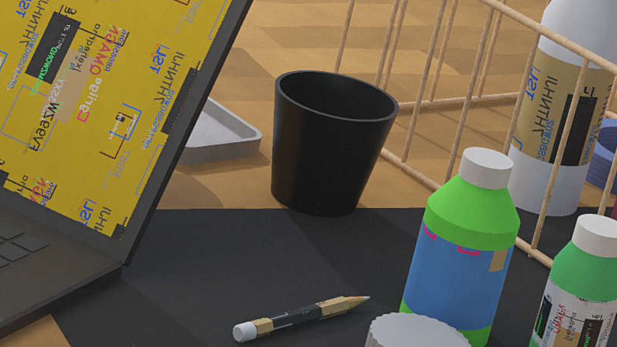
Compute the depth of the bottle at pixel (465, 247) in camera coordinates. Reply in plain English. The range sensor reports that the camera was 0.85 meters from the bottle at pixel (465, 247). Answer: The answer is 0.85 meters.
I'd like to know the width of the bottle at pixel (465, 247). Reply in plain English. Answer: 0.043 meters wide.
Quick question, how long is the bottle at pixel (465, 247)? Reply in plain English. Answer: It's 0.082 meters long.
